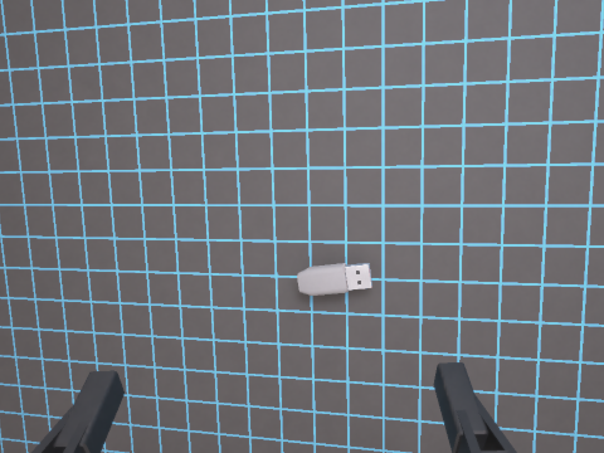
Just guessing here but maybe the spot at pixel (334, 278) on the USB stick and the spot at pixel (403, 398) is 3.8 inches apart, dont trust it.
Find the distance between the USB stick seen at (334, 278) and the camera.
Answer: About 8.9 inches from the camera.
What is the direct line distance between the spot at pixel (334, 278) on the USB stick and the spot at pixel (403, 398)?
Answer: Somewhere around 2.9 inches.
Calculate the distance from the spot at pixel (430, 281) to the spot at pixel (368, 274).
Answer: 1.2 inches or so.
